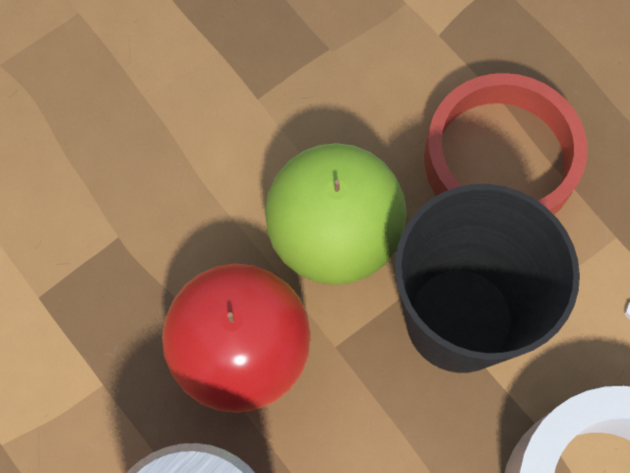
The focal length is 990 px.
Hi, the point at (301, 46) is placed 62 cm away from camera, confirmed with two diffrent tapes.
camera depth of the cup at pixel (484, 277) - 56.5 cm
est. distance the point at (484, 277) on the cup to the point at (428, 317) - 4 cm
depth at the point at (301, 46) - 62 cm
